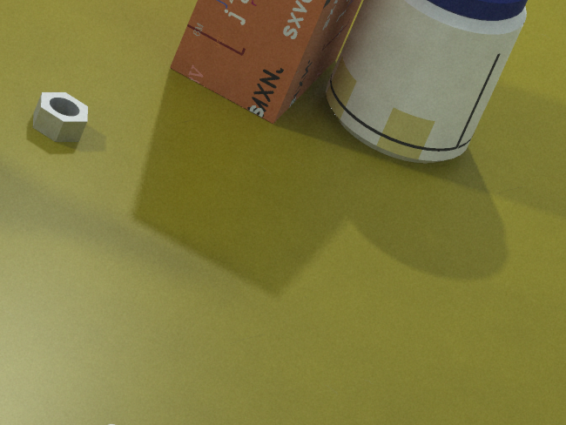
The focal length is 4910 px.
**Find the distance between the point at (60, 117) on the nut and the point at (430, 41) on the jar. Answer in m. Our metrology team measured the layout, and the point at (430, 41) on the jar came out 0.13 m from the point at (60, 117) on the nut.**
0.13 m

